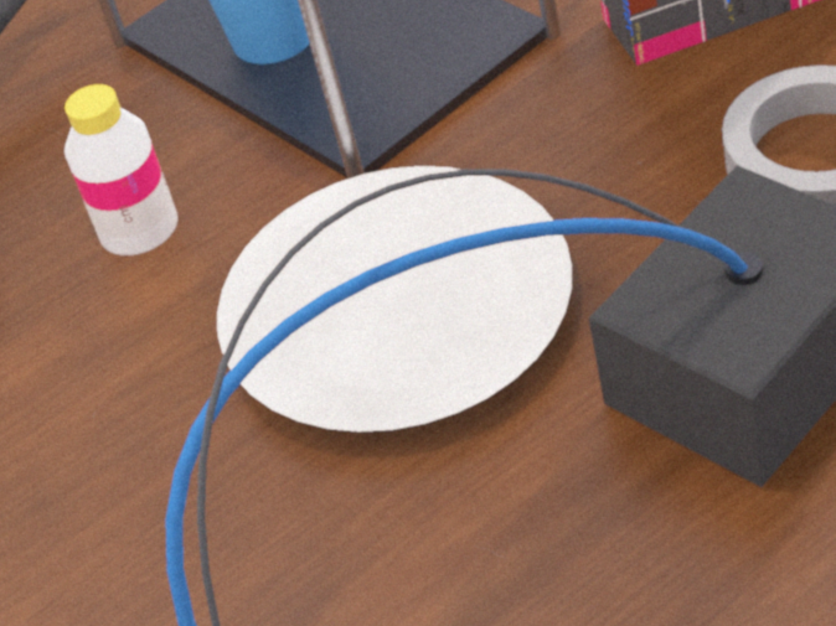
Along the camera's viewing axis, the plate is 103.6 centimeters out.
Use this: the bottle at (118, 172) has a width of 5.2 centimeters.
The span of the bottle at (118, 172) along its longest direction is 11.8 centimeters.
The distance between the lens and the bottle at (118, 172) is 118.6 centimeters.
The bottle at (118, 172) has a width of 5.2 centimeters.
